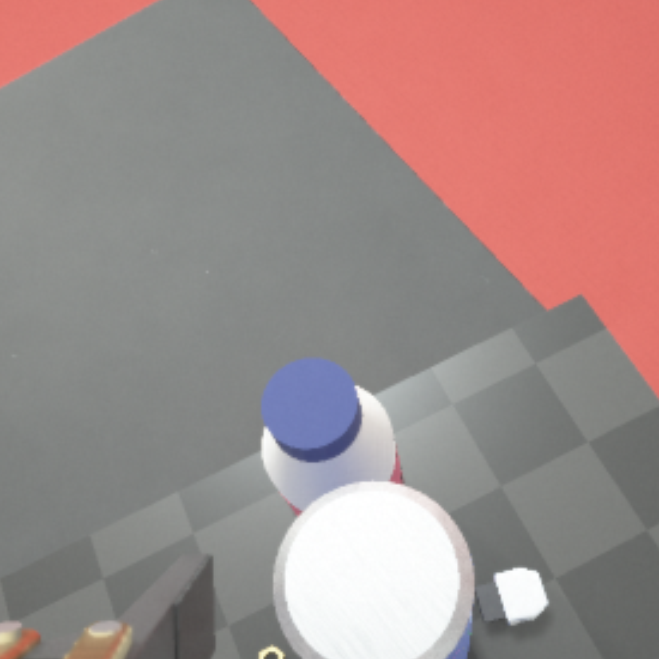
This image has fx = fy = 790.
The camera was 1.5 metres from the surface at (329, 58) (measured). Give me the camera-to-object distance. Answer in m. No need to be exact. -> 1.5 metres
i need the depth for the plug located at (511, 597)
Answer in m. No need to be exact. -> approximately 0.34 metres
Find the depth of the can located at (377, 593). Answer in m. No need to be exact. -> approximately 0.22 metres
